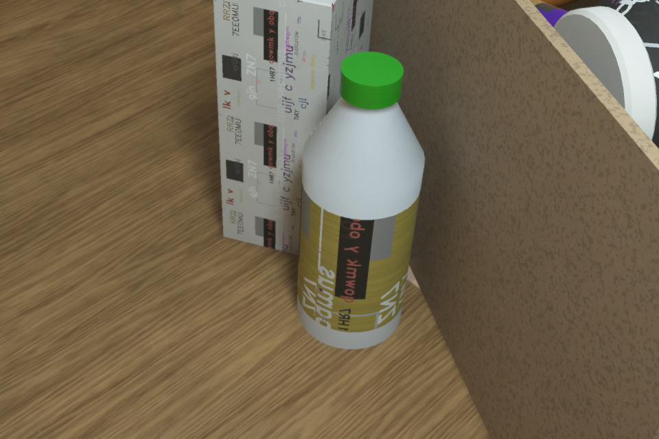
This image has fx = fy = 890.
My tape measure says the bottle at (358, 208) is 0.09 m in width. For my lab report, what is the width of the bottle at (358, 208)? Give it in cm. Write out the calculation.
Physical size ≈ 9.0 cm, as given
Answer: 9.0 cm
